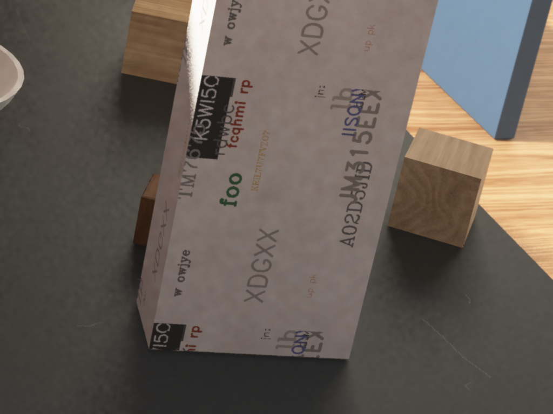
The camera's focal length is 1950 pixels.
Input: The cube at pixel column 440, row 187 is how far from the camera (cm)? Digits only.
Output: 93.7
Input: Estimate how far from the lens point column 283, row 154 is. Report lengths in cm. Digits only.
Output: 77.8
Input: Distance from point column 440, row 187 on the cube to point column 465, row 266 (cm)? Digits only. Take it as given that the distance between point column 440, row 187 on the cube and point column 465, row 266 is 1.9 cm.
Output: 1.9
